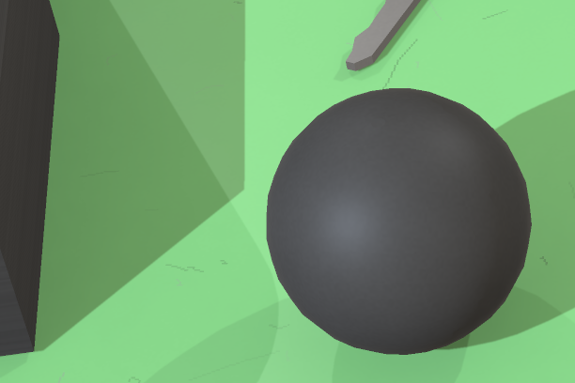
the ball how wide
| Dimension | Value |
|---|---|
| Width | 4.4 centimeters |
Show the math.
Real span: about 4.4 cm (your figure)
So the width is 4.4 cm.
